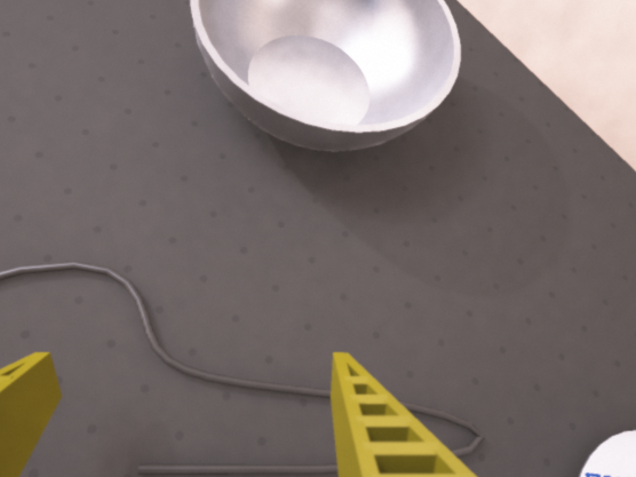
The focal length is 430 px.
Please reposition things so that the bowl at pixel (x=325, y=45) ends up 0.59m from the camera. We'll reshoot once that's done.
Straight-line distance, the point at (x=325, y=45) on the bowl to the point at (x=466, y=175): 0.1m.
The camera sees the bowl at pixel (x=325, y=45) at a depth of 0.23m.
